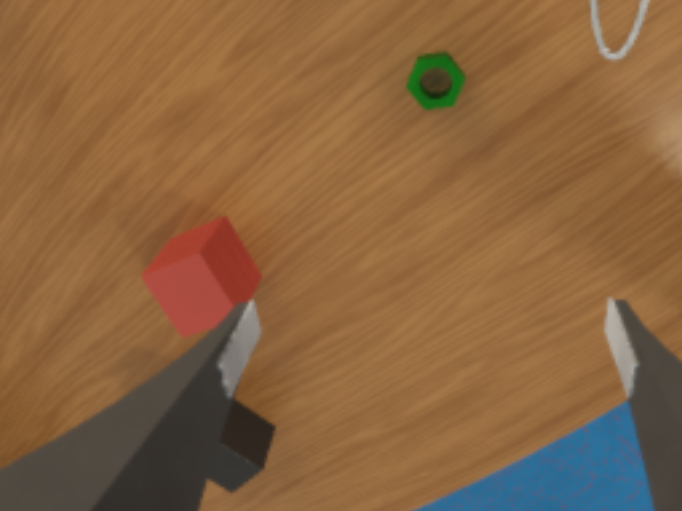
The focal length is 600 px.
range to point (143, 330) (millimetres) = 513
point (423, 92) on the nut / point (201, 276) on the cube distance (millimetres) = 191
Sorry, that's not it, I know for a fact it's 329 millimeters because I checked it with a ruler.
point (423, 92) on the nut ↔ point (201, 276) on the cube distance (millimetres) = 329
